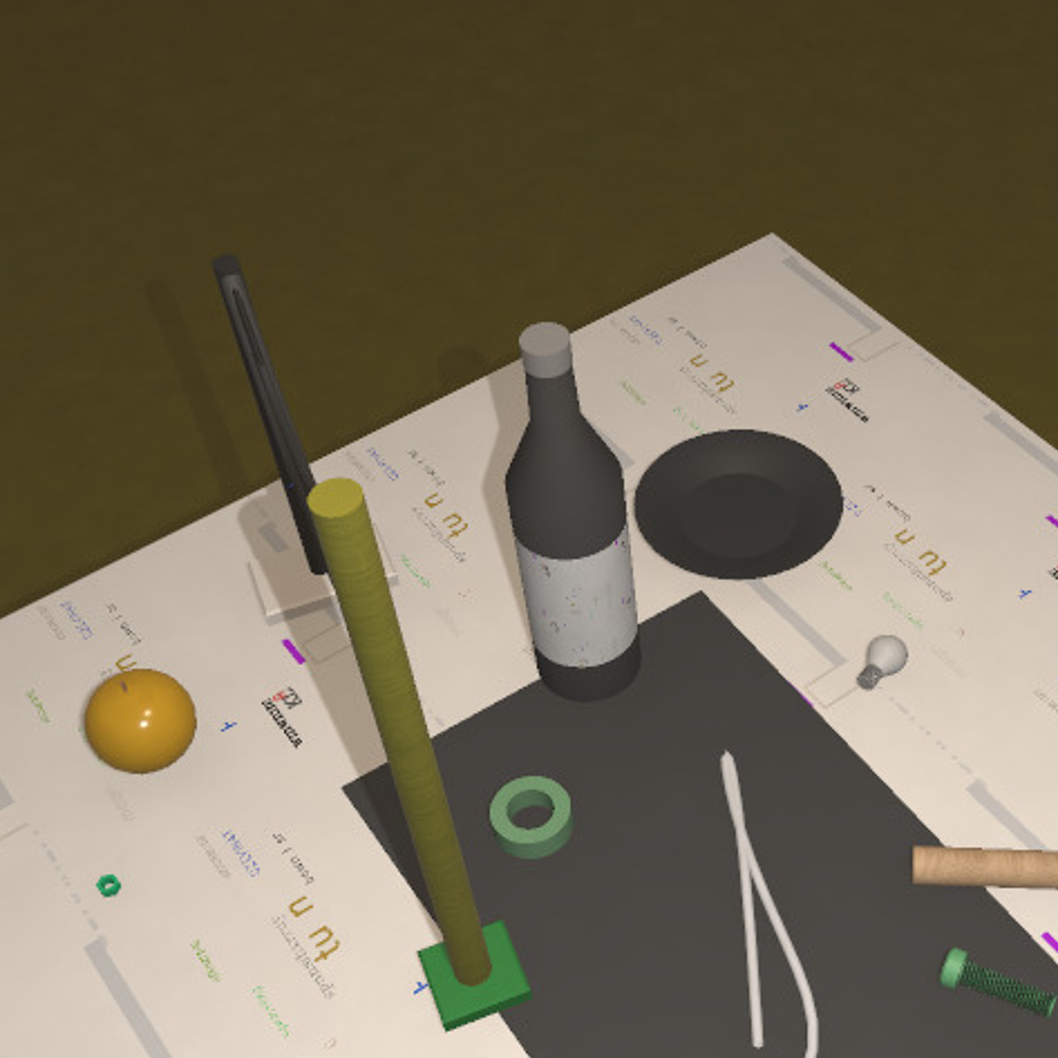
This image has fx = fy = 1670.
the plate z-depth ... 52 inches
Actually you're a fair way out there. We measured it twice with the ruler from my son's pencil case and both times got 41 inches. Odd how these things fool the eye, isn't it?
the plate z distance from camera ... 41 inches
